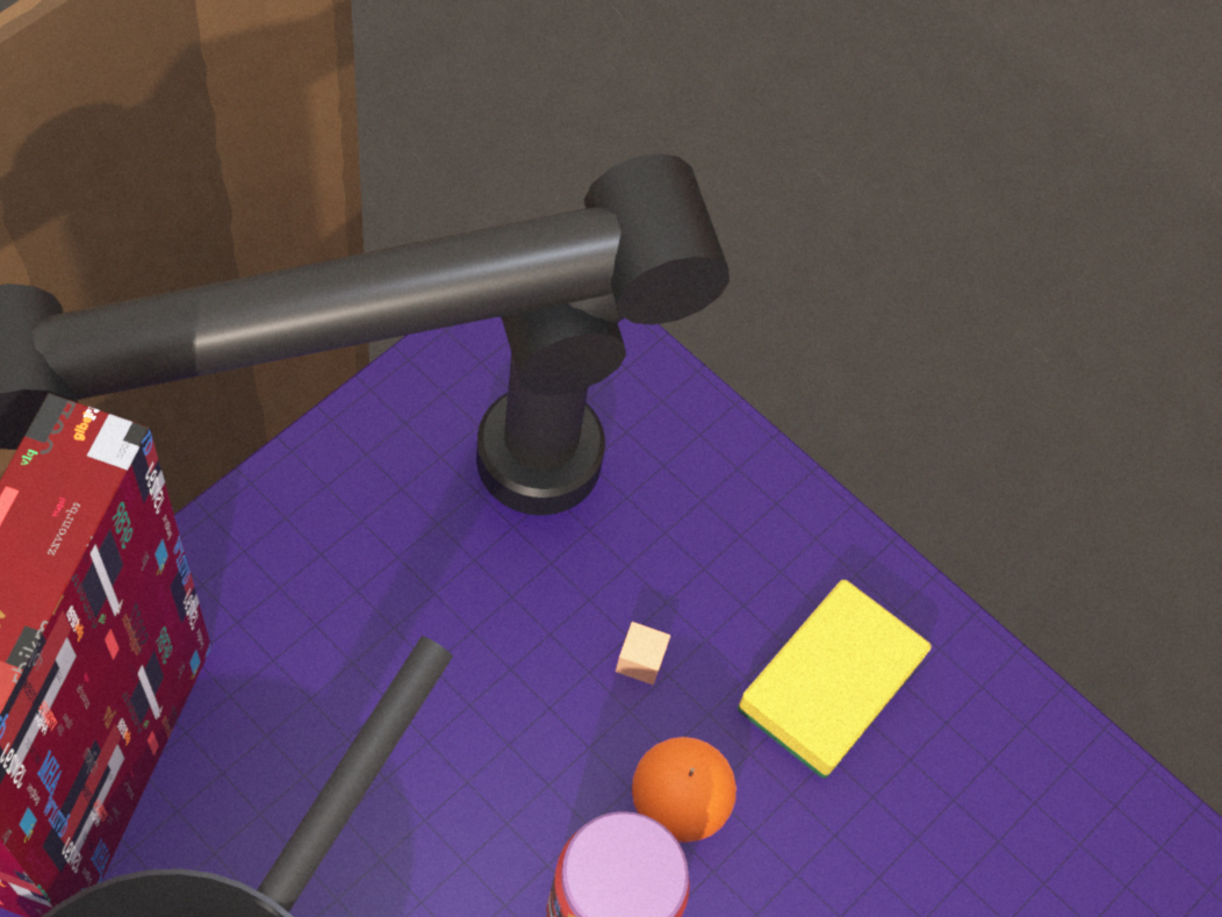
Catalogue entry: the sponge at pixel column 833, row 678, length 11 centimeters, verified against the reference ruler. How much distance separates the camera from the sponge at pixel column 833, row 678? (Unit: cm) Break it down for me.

Real size ≈ 11.0 cm, as given
Opposite edges: (779, 743), (887, 610)
Size in pixels = sqrt((887 - 779)^2 + (743 - 610)^2) = 171 px
Focal length ≈ 1760 px
Depth = focal length * real size / size in pixels = 1760 * 11.0 / 171 = 113.2 cm
